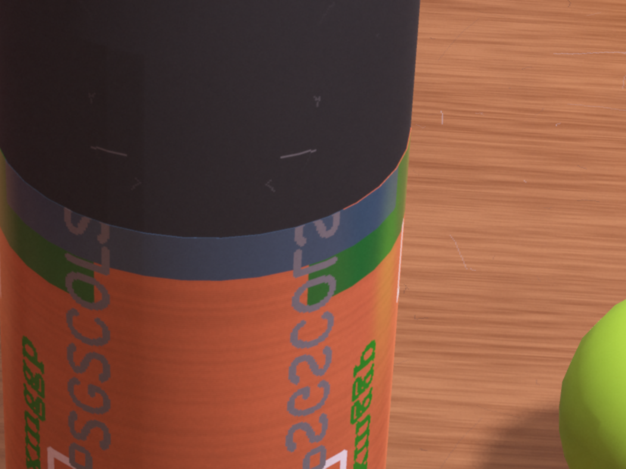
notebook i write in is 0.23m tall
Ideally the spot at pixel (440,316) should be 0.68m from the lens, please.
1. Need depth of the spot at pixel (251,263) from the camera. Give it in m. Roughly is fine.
0.45m
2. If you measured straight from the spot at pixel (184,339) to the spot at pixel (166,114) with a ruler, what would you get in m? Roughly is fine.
0.05m
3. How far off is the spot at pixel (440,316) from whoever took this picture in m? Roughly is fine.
0.67m
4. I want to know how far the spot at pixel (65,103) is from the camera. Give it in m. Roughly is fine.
0.43m
